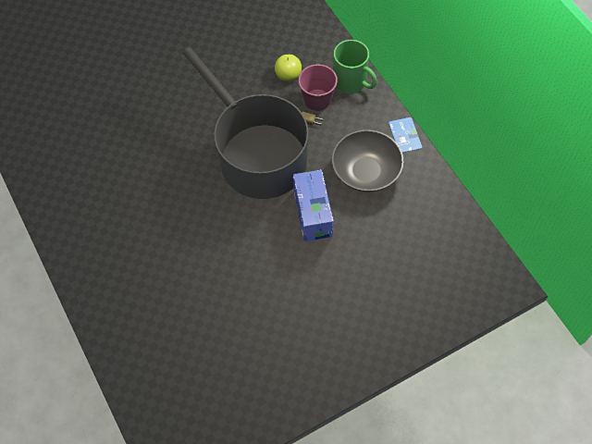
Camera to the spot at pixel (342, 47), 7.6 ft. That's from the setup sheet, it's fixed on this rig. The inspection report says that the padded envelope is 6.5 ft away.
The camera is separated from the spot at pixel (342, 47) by 7.6 ft.
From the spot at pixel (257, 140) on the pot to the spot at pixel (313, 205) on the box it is 1 ft.
